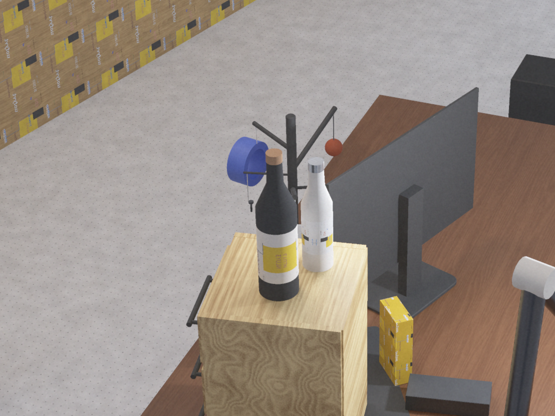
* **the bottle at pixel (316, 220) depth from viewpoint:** 2.8 metres.
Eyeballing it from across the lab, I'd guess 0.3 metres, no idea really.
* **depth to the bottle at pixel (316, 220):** 2.8 metres.
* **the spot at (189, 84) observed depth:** 6 metres.
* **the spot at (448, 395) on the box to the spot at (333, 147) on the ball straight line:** 0.7 metres.
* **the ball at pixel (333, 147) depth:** 3.5 metres.
